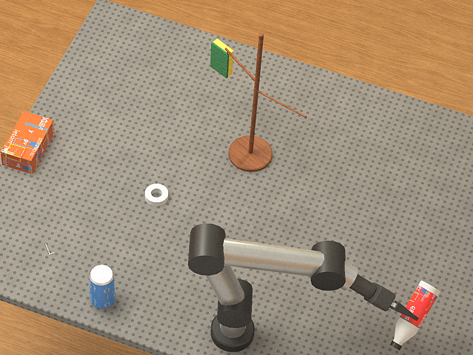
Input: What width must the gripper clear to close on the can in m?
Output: About 0.06 meters.
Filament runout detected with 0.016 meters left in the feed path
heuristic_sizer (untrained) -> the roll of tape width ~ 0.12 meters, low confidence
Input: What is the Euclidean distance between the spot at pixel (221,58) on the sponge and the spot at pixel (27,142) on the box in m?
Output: About 0.61 meters.
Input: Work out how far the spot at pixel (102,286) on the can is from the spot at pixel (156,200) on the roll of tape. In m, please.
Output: About 0.39 meters.
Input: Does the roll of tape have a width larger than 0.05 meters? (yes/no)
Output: Yes.
